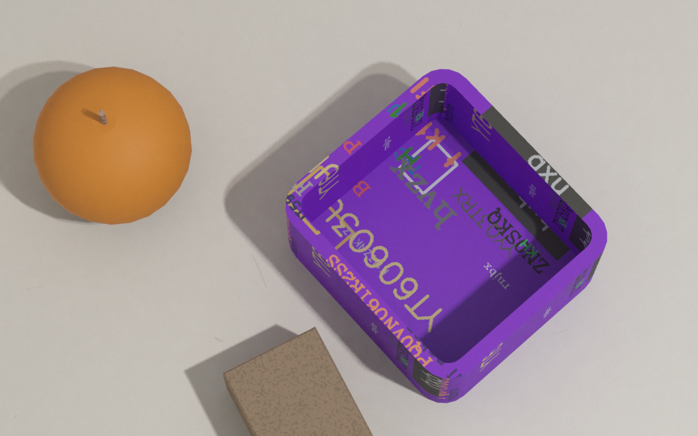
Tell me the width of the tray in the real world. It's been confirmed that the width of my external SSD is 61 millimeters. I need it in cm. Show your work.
Depth: about 82.5 cm
Edges: (351, 317), (534, 149)
Size in the image = sqrt((534 - 351)^2 + (317 - 149)^2) = 248 px
Focal length: about 2070 px
Physical size = depth * size in the image / focal length = 82.5 * 248 / 2070 = 9.9 cm
